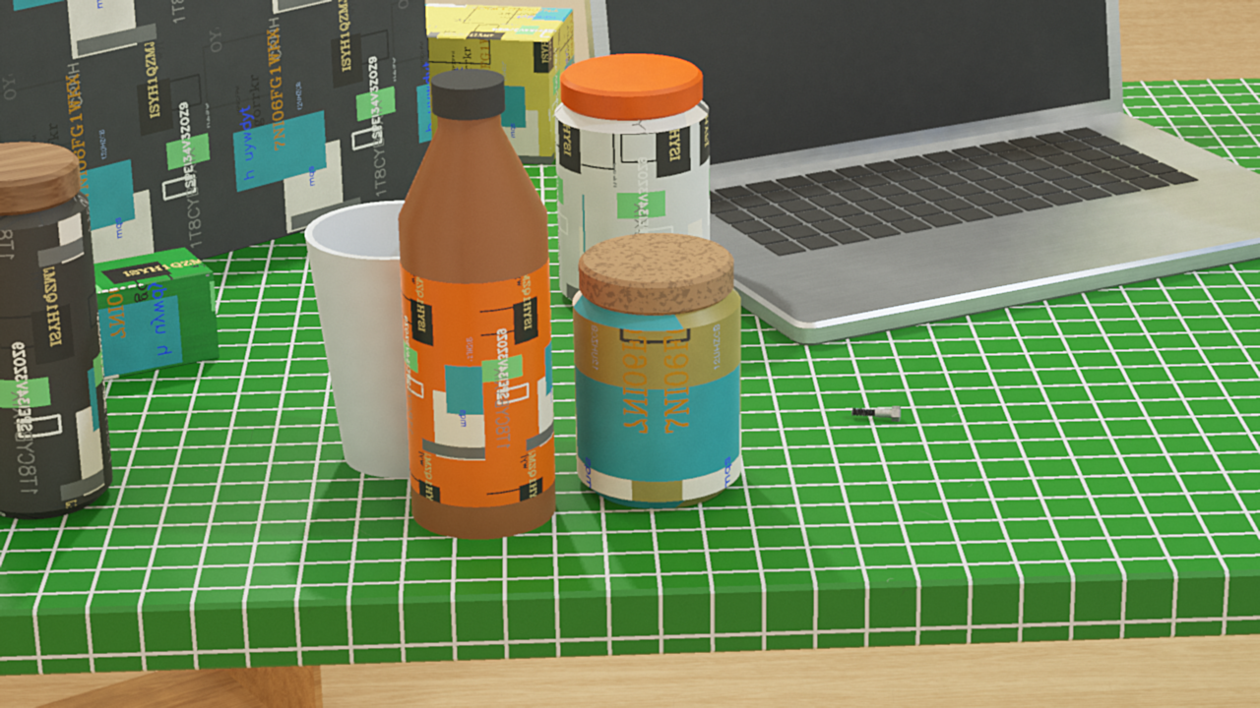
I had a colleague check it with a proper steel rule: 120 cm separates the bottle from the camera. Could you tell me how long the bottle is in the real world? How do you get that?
Distance from the camera = 120.0 cm, as given
Endpoints: (466, 69), (486, 538)
Apparent size = √((486 − 466)² + (538 − 69)²) = 469 px
Focal length ≈ 2960 px
Physical size = distance from the camera × apparent size / focal length = 120.0 × 469 / 2960 = 19.0 cm
